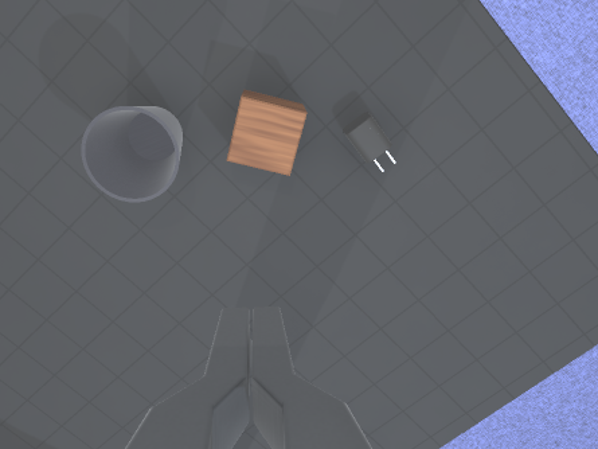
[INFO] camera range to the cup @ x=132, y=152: 0.424 m
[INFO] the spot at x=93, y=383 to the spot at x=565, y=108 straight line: 1.334 m
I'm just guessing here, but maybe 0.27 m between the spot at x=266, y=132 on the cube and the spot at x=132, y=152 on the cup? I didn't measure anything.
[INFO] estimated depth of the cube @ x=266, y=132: 0.381 m
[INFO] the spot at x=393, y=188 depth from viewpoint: 0.463 m
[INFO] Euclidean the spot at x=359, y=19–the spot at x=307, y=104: 0.083 m
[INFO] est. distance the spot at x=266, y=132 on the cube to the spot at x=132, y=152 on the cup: 0.134 m
